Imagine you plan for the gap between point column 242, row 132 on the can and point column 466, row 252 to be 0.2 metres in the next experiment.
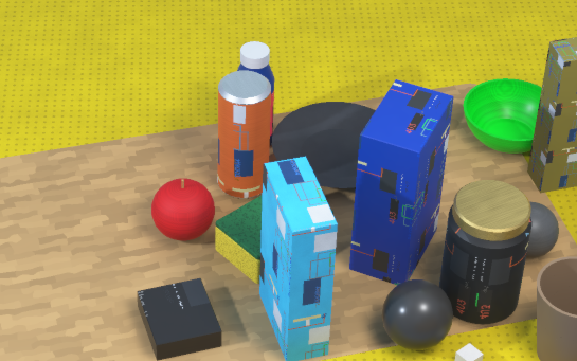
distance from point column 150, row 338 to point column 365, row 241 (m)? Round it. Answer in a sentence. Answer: Between point column 150, row 338 and point column 365, row 241, the distance is 0.2 metres.
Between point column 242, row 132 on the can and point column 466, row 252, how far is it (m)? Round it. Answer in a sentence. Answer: Taking depth into account, point column 242, row 132 on the can and point column 466, row 252 are 0.3 metres apart.
